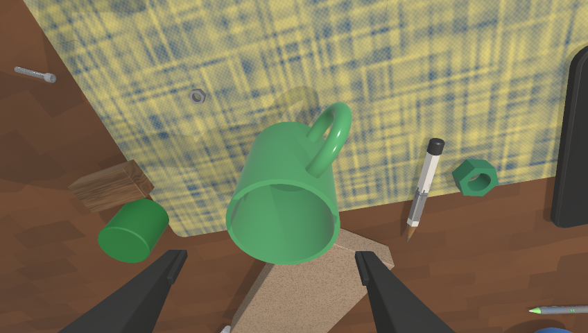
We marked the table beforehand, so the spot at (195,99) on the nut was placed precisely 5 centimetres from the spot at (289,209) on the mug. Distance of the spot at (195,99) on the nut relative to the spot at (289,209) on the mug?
5 centimetres
